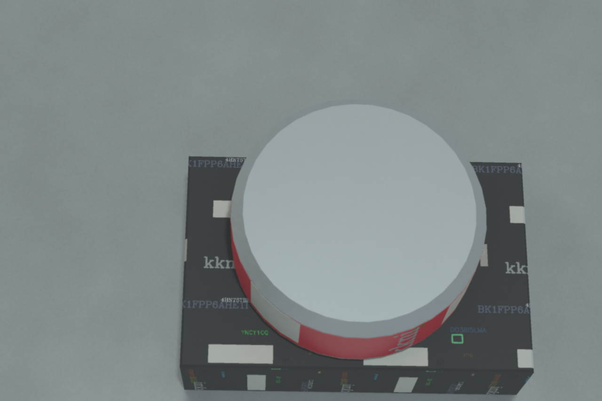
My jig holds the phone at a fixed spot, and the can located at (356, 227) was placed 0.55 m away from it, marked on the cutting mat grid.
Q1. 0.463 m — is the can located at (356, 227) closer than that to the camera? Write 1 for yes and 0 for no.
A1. 0

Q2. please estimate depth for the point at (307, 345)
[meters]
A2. 0.565

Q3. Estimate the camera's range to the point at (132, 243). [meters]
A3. 0.637

